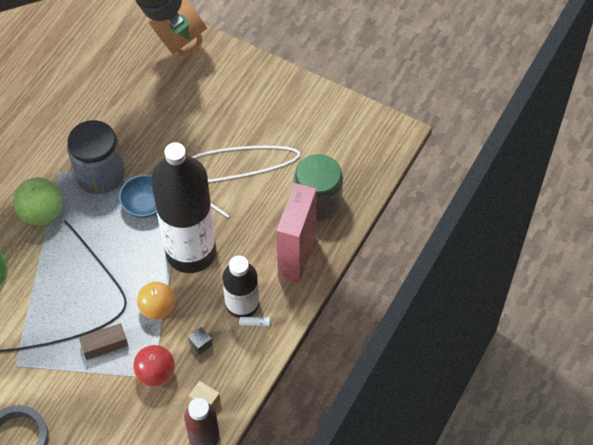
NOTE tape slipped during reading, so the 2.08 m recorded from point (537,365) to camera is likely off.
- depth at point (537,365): 2.77 m.
